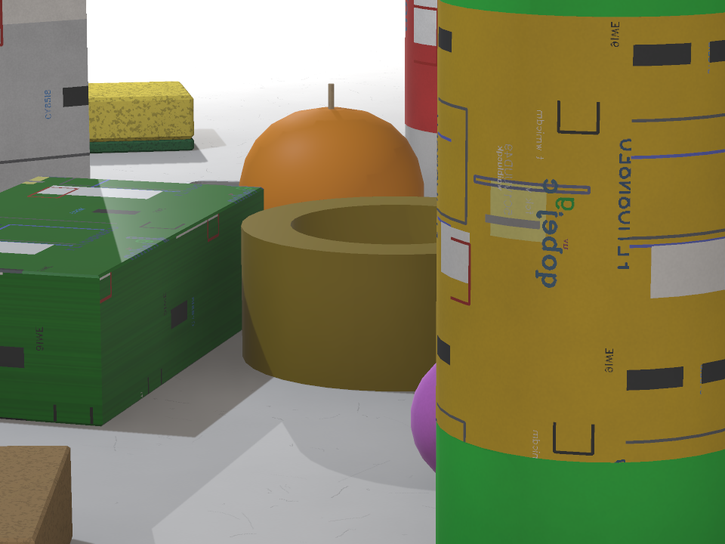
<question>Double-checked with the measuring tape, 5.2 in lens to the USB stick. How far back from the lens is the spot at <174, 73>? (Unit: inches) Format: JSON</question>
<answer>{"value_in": 68.1}</answer>
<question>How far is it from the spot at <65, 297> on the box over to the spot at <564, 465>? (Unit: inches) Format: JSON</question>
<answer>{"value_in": 9.3}</answer>
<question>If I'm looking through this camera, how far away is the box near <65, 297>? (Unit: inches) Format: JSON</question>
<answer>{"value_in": 34.6}</answer>
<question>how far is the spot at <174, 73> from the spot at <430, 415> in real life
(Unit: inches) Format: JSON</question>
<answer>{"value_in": 37.7}</answer>
